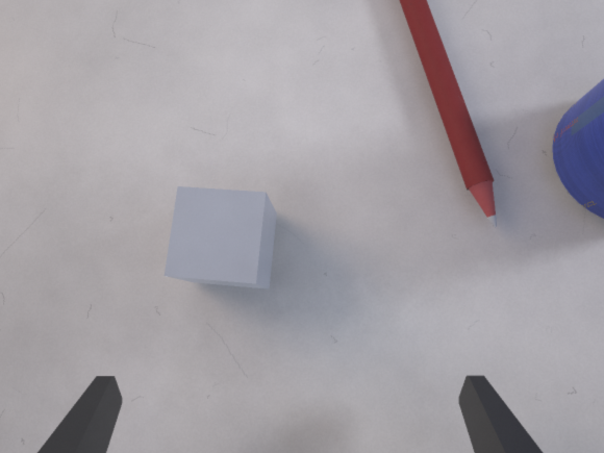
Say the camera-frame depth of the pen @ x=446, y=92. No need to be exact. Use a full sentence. The distance from the camera to the pen @ x=446, y=92 is 16 centimetres.
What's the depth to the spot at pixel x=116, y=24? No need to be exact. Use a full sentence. The depth of the spot at pixel x=116, y=24 is 19 centimetres.
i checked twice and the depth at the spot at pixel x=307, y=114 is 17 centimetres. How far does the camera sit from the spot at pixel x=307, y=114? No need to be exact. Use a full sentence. The spot at pixel x=307, y=114 sits 17 centimetres from the camera.
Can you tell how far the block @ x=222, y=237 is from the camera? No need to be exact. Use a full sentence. In camera coordinates, the block @ x=222, y=237 has a depth of 13 centimetres.
